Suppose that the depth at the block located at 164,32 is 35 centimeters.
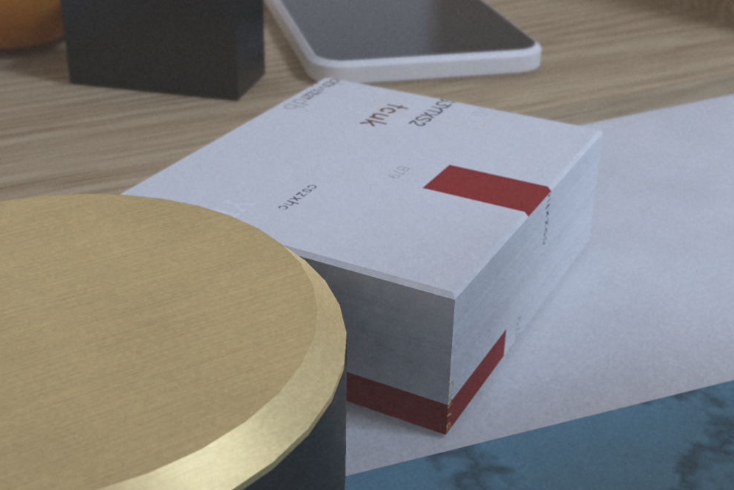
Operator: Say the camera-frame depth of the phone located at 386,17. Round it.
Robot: approximately 42 centimeters
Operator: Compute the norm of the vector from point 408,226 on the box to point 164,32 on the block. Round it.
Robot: approximately 17 centimeters
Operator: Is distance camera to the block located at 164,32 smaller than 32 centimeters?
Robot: no
